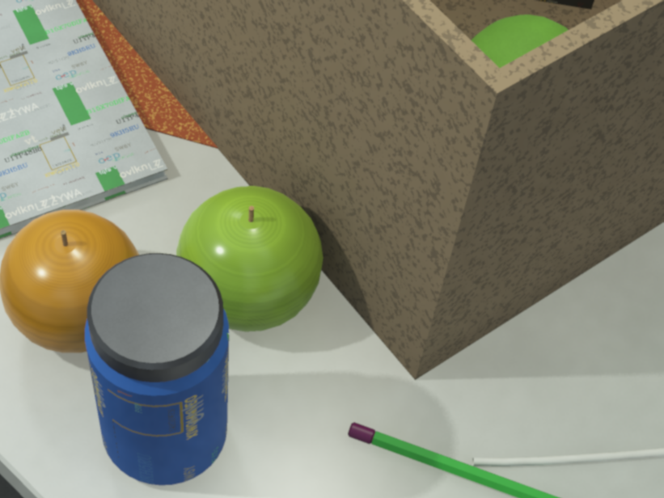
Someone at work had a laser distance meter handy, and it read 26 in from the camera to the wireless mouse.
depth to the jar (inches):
20.3
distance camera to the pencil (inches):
24.2
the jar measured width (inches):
2.3
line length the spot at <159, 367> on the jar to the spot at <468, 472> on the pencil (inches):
7.2
